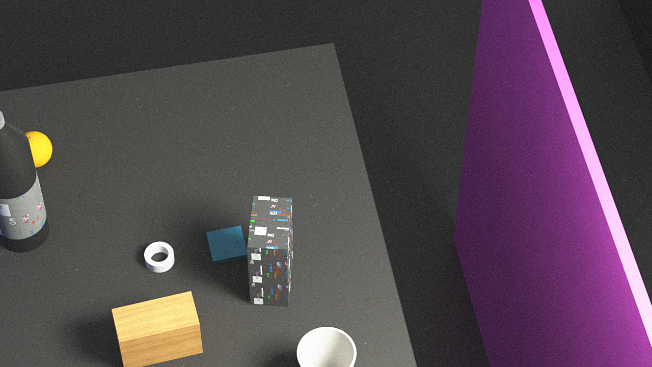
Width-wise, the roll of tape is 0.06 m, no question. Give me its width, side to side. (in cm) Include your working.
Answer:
Real size ≈ 6.0 cm (given)
No estimate is needed, so the answer is 6.0 cm.
